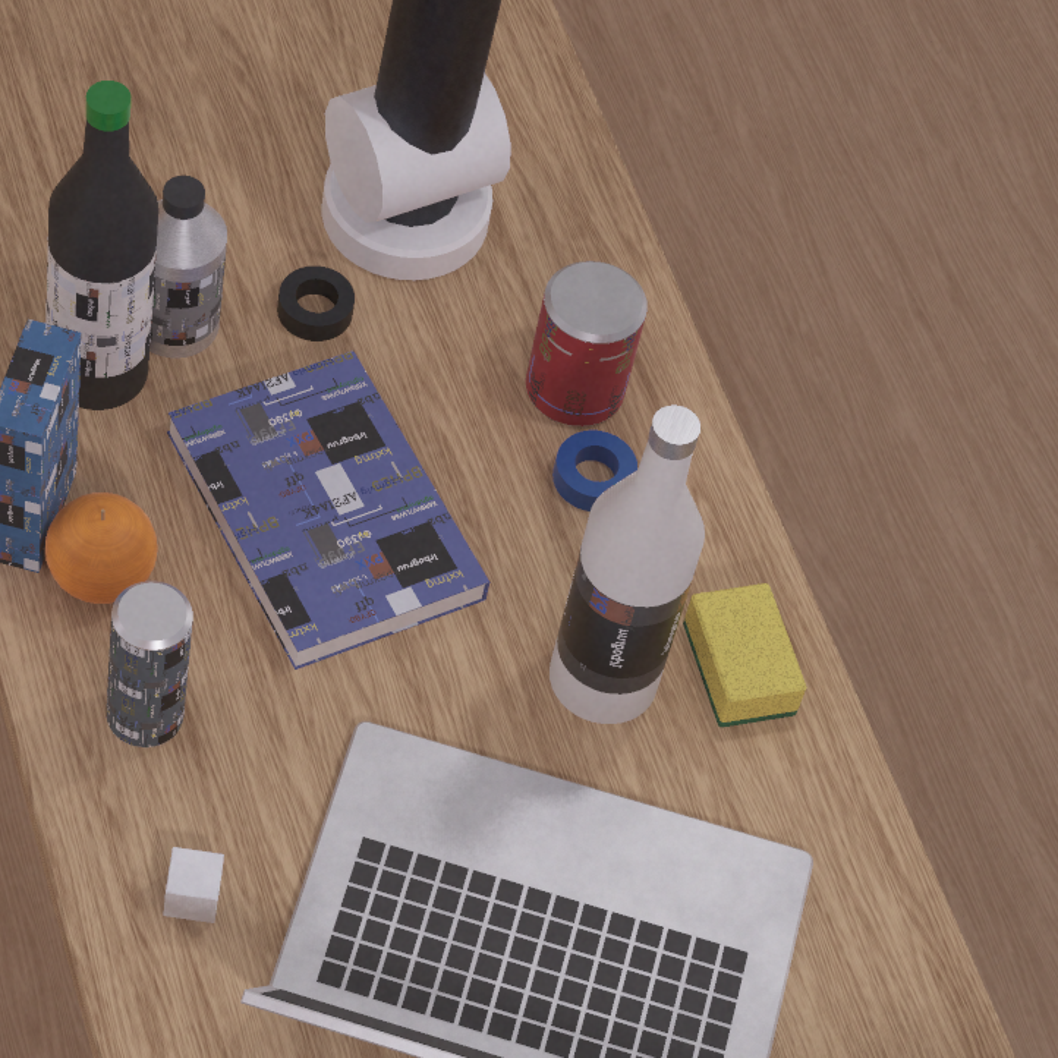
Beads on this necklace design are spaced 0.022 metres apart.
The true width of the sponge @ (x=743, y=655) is 0.07 metres.
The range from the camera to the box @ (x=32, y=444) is 2.18 metres.
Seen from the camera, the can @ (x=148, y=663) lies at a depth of 2.13 metres.
